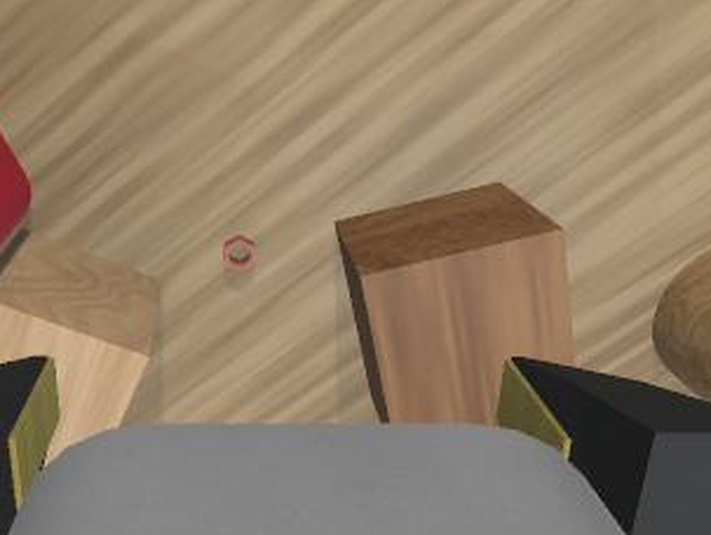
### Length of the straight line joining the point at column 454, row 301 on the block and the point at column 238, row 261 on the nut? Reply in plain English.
approx 7.1 cm

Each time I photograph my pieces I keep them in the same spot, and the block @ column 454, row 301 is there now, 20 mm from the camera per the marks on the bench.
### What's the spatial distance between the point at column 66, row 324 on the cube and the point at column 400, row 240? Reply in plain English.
Somewhere around 9.6 cm.

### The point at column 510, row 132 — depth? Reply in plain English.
Its depth is about 22.5 cm.

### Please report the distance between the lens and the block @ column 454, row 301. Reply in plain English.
I think there's been a mix-up: it looks like 19.5 cm, not 20 mm.

